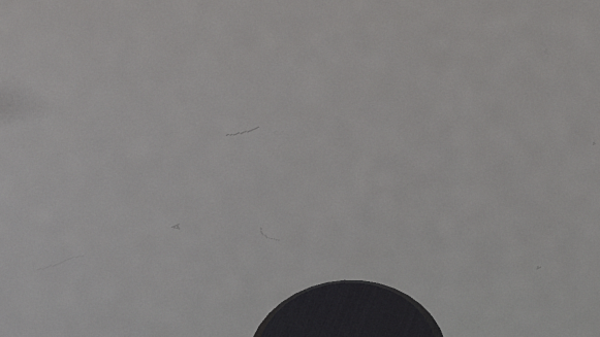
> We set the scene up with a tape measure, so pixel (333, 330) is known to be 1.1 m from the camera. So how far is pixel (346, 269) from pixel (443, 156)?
It comes to 0.082 m.
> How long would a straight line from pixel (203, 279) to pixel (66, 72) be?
I get 0.152 m.
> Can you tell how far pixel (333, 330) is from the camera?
You said it's 1.1 m.
